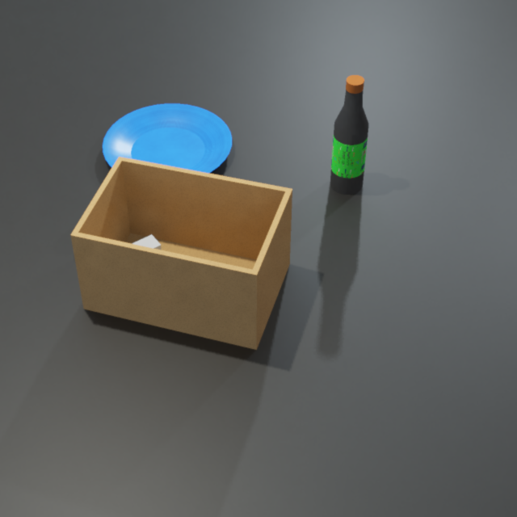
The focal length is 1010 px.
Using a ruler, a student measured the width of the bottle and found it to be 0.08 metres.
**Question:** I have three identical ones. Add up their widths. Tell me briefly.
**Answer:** Going by the figure you gave, it's 0.24 metres.

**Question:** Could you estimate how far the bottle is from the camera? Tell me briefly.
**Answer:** The depth of the bottle is 2.45 metres.

